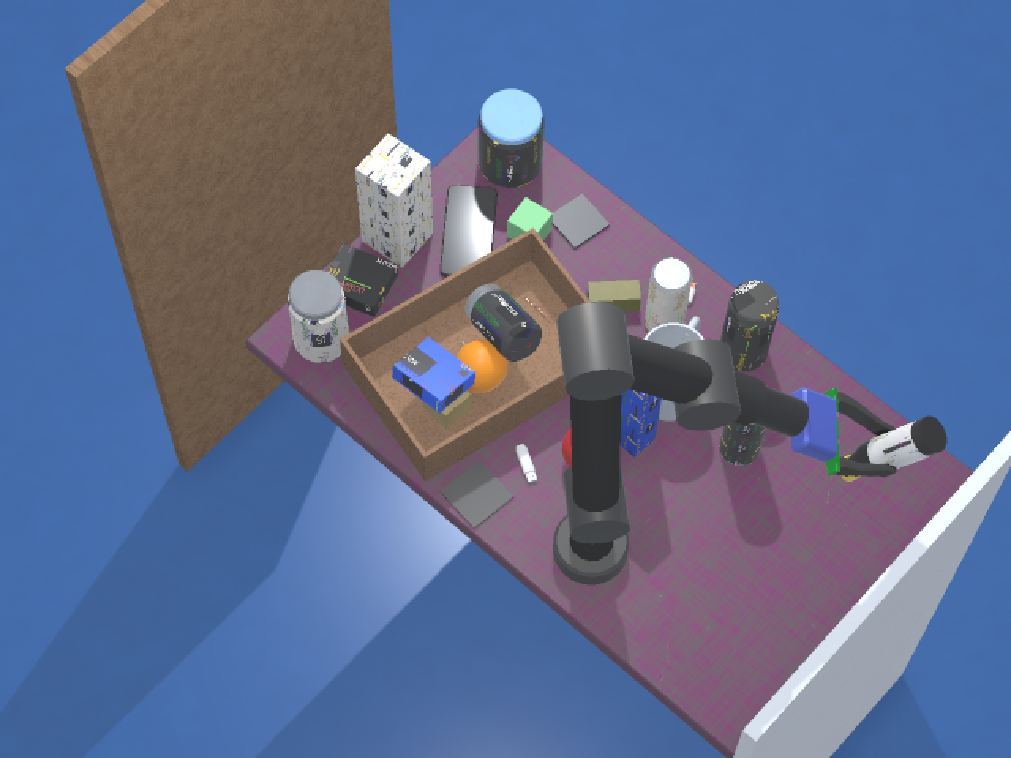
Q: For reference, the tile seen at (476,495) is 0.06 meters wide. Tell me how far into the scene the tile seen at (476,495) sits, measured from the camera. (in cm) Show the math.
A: Physical size = 6.0 cm (your figure)
Endpoints: (459, 510), (495, 477)
Size in pixels = √((495 − 459)² + (510 − 477)²) = 49 px
Focal length ≈ 2260 px
Depth = focal length × physical size ÷ size in pixels = 2260 × 6.0 ÷ 49 = 276.7 cm
